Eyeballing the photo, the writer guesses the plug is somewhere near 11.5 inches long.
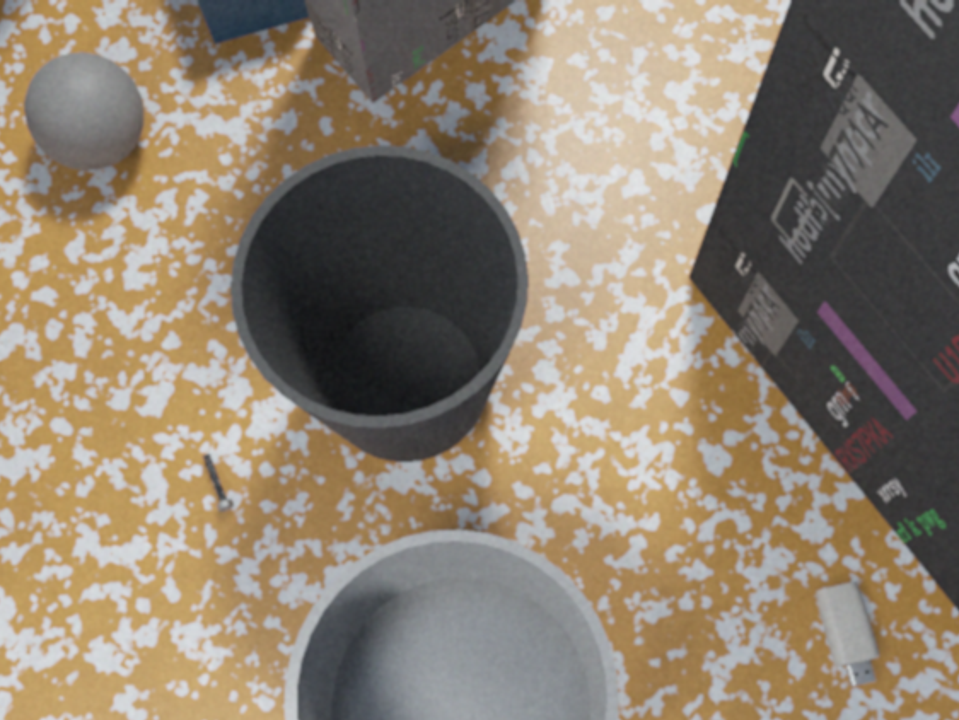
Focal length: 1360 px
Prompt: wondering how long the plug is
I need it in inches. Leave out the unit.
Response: 1.2

